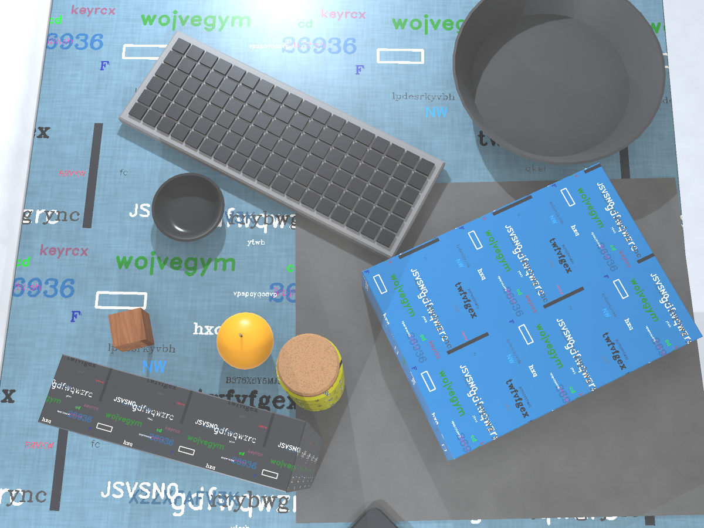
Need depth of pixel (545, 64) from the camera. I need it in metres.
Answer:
0.946m
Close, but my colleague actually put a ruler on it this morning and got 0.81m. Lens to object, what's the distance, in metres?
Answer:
0.81m
